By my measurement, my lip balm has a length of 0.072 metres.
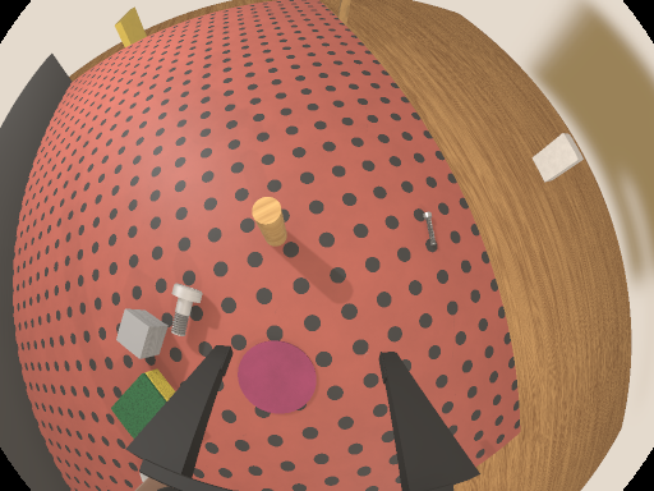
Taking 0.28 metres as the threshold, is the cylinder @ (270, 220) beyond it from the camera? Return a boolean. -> False
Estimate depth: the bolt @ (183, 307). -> 0.24 metres.
